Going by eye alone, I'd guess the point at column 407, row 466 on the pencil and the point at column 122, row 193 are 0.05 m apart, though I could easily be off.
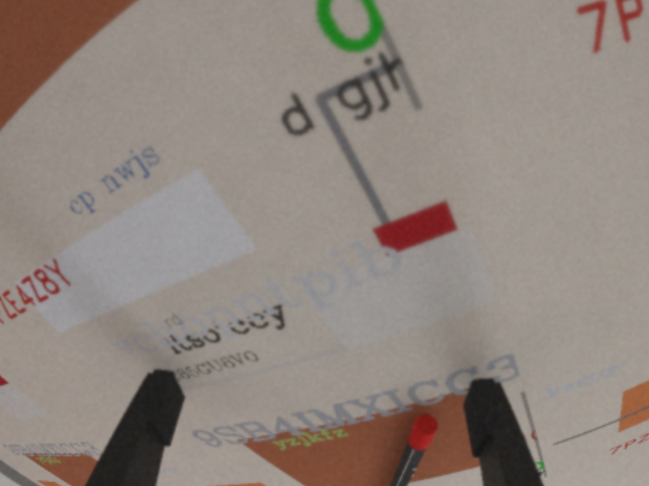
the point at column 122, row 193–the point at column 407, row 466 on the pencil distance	0.14 m
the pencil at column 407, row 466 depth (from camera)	0.15 m
